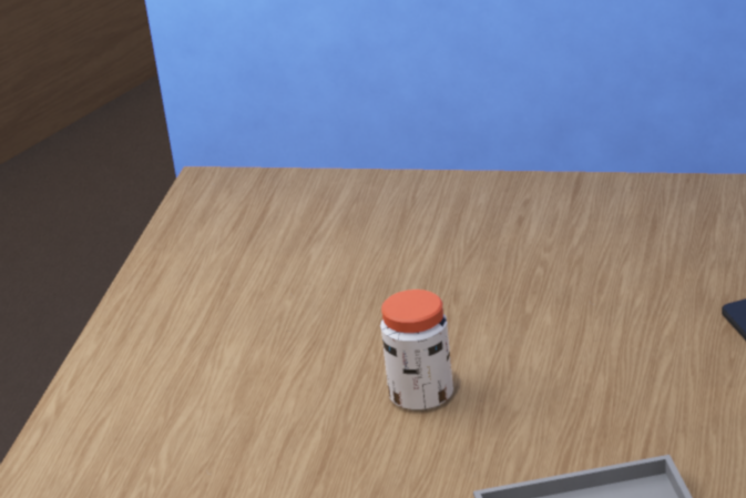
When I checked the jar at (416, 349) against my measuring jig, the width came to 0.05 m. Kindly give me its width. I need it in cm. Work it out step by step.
Actual size ≈ 5.0 cm (given)
There's nothing to calculate: the width is 5.0 cm.
